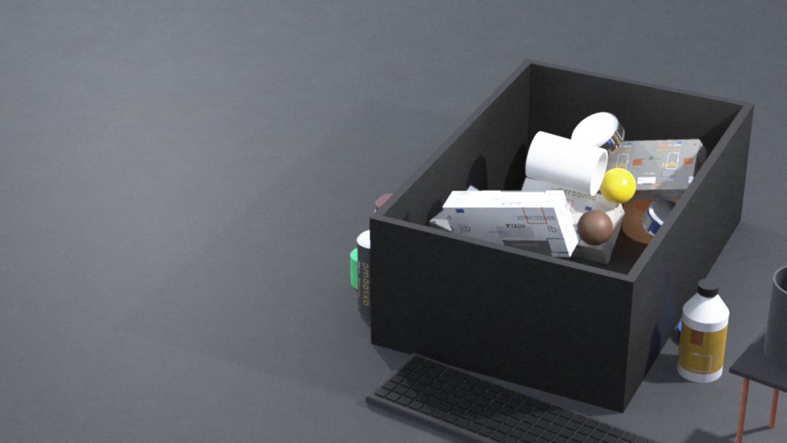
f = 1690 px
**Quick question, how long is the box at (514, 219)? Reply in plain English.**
Around 0.6 ft, longest side.

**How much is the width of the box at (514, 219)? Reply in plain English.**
Around 0.3 ft across.

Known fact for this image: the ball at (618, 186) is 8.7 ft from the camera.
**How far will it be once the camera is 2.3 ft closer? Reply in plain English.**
Going by the figure you gave, it's 6.4 ft.

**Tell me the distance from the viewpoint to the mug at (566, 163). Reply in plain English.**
The depth is 8.6 ft.

